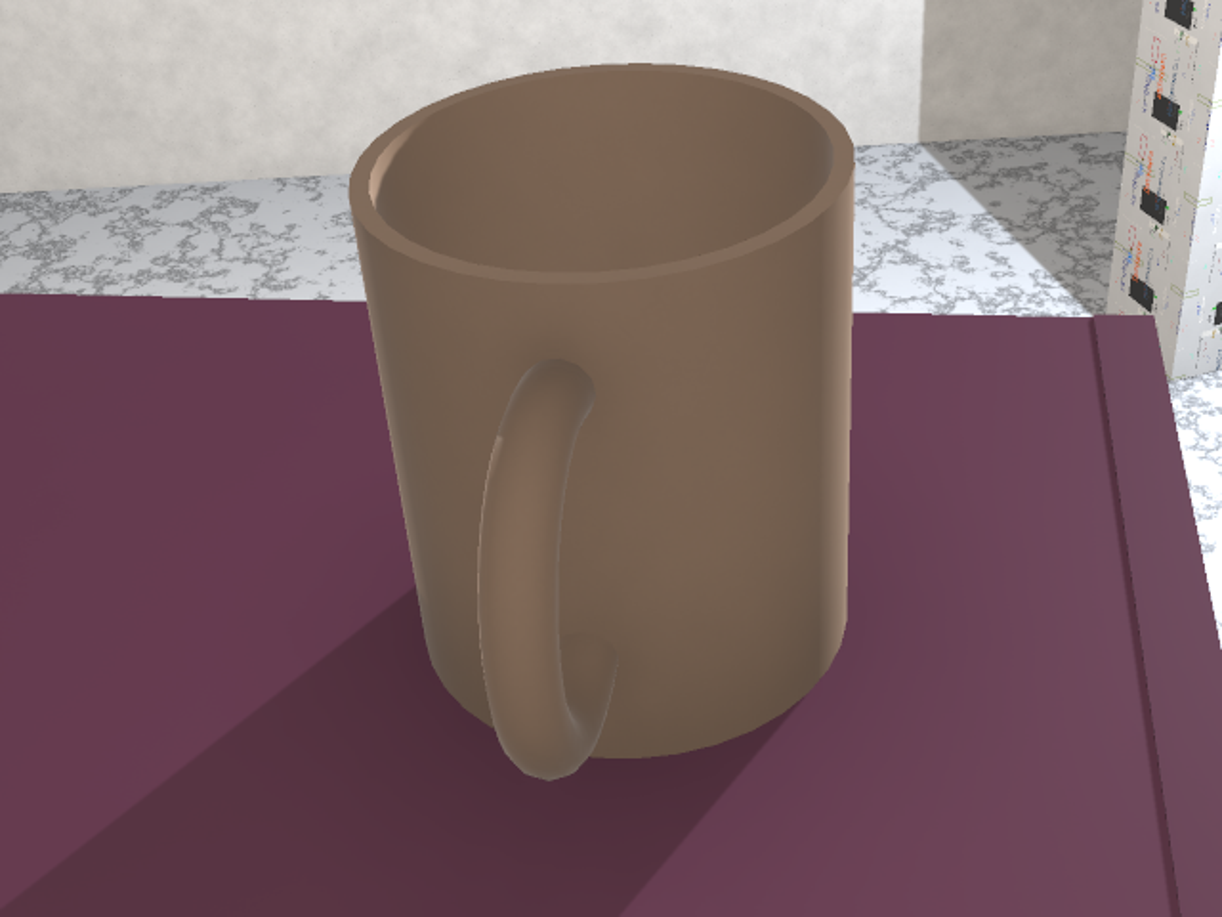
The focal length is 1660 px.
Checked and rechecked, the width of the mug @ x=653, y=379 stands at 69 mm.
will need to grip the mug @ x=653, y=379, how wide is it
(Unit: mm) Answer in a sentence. The mug @ x=653, y=379 measures 69 mm across.
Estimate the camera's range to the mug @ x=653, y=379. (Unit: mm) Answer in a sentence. The z-distance from the camera to the mug @ x=653, y=379 is 220 mm.
